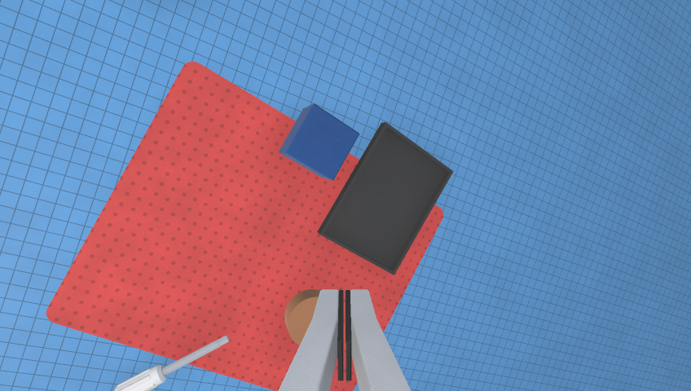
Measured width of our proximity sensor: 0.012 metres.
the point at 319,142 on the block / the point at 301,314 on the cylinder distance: 0.19 metres
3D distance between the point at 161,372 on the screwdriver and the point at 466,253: 0.37 metres
